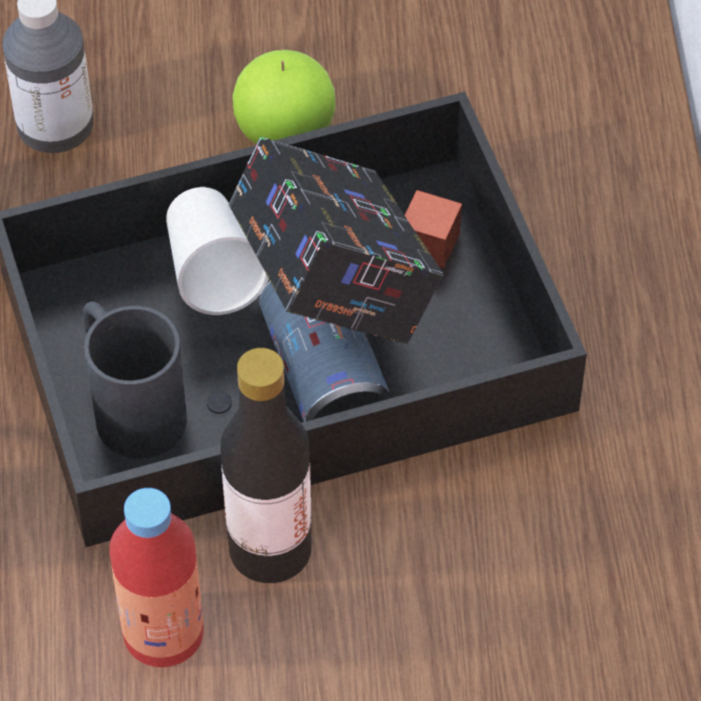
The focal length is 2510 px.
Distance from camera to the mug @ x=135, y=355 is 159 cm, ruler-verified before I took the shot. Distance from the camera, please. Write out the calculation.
Distance from the camera: about 159.0 cm, as given
No estimate is needed, so the answer is 159.0 cm.
